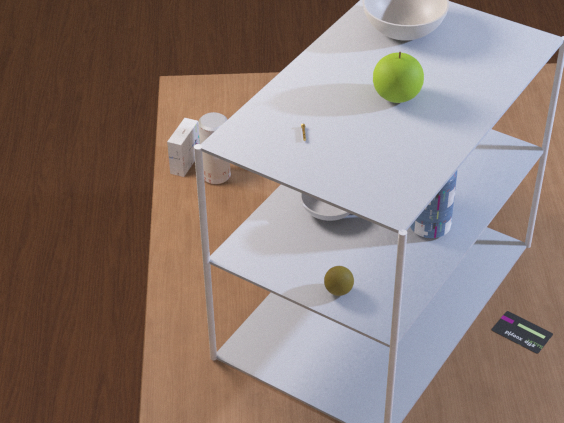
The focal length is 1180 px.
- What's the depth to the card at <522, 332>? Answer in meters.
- 1.91 metres.
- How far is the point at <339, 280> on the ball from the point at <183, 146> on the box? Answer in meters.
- 0.62 metres.
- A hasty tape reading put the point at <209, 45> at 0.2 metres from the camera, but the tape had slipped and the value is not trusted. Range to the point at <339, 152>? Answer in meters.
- 1.58 metres.
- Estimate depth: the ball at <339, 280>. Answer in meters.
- 1.65 metres.
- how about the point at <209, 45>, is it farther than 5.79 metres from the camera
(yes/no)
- No.
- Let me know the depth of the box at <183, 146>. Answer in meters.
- 2.17 metres.
